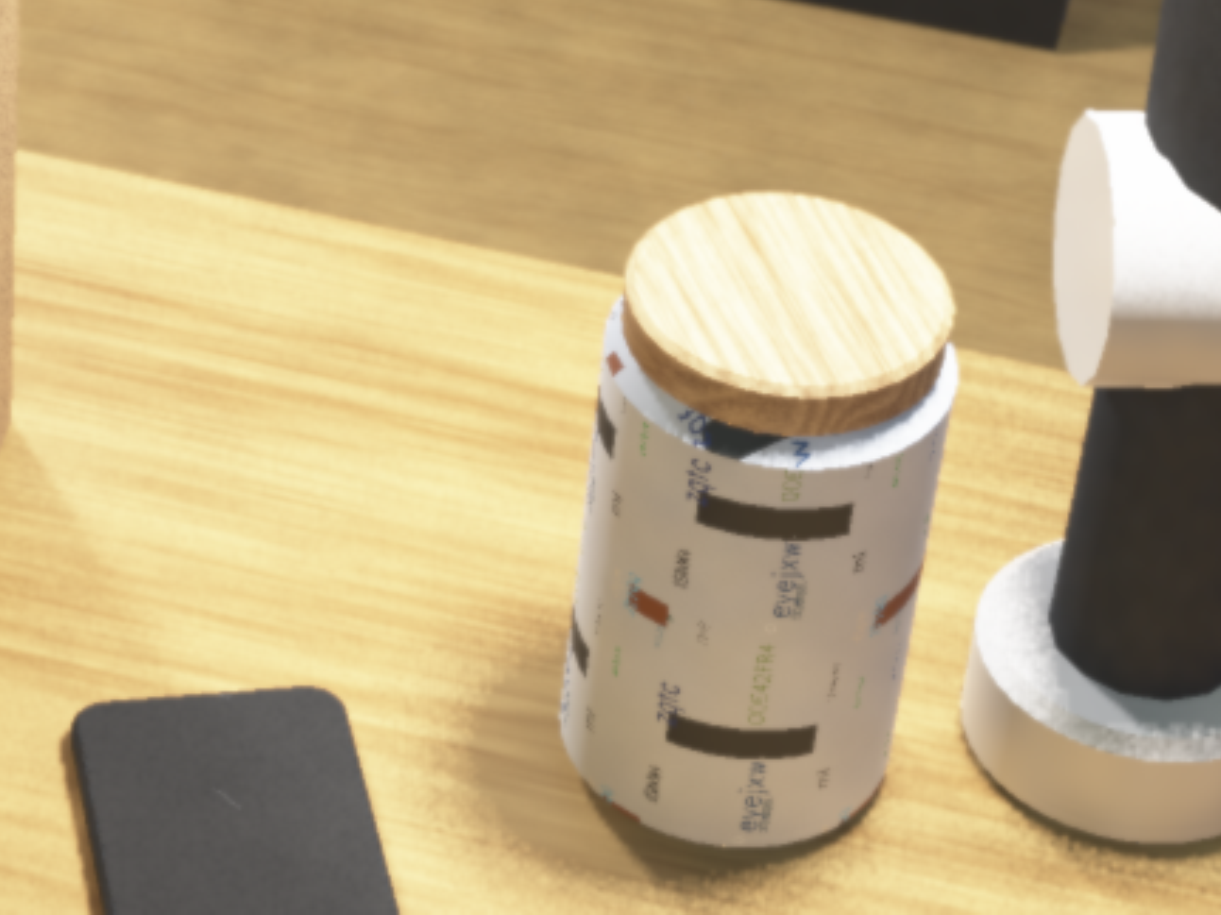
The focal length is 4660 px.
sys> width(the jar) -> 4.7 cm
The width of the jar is 4.7 cm.
